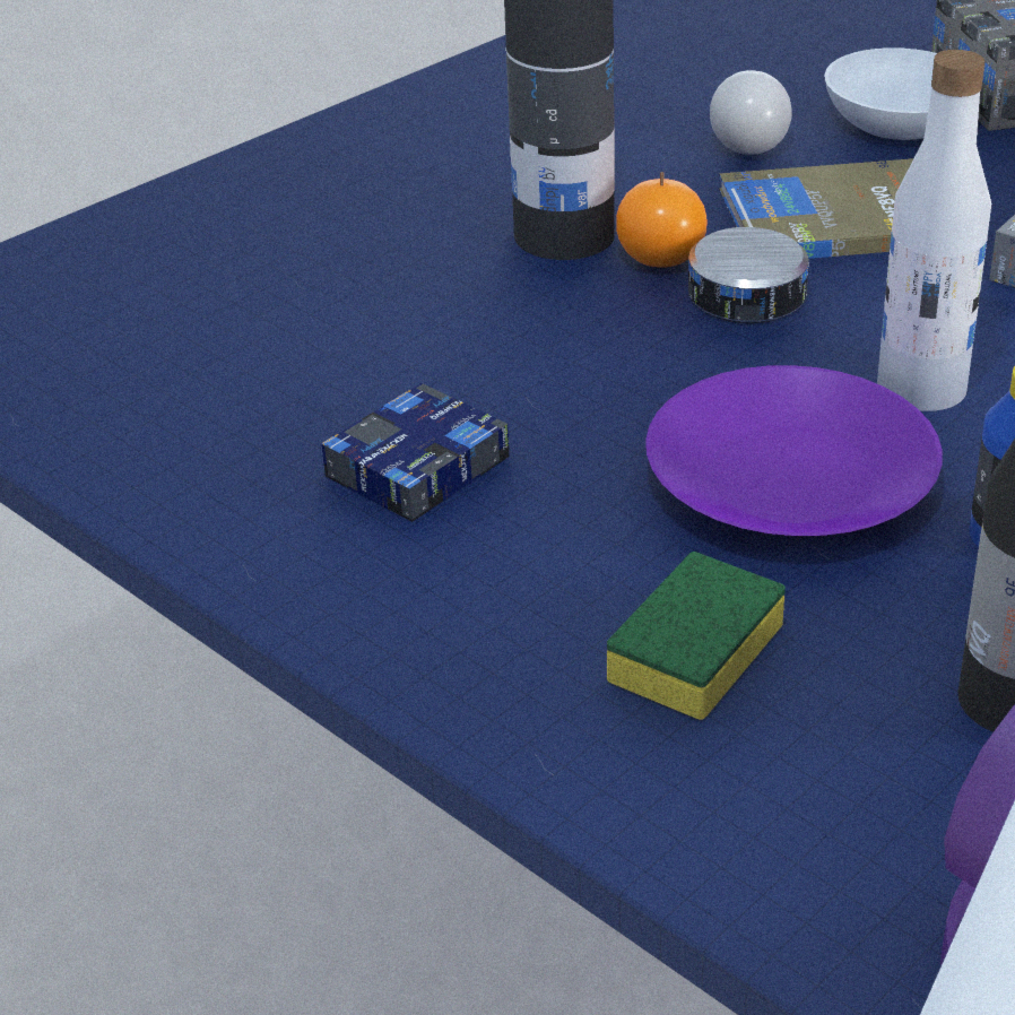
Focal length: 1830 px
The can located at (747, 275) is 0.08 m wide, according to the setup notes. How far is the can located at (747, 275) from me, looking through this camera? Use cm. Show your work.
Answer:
True size = 8.0 cm (given)
Edge pixels: (688, 275), (807, 275)
Apparent size = 807 - 688 = 119 px
Distance = focal length × true size / apparent size = 1830 × 8.0 / 119 = 123.0 cm
